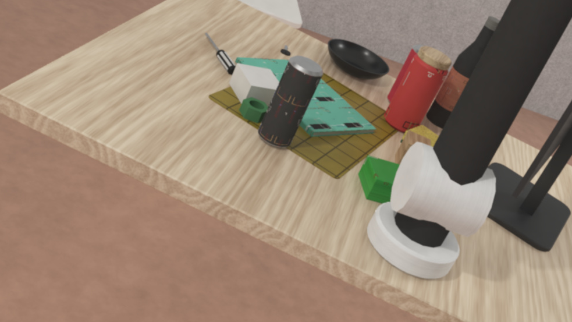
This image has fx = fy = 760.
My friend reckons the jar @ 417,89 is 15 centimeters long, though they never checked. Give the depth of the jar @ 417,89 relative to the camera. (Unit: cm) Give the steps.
Real size ≈ 16.0 cm
Edge pixels: (396, 130), (438, 50)
Apparent size = √((438 − 396)² + (130 − 50)²) = 90 px
Depth = focal length × real size ÷ apparent size = 760 × 16.0 ÷ 90 = 135.1 cm
